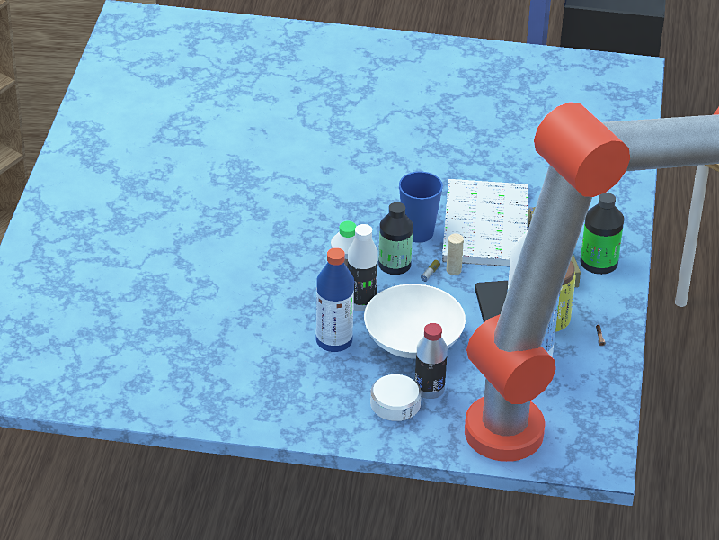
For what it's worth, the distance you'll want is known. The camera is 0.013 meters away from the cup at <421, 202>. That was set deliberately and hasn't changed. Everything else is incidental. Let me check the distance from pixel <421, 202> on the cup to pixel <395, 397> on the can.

Somewhere around 0.44 meters.

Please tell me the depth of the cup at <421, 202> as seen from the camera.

That 0.013 meters doesn't fit this picture. I'd estimate 3.79 meters.

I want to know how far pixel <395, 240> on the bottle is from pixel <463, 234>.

That's roughly 0.17 meters.

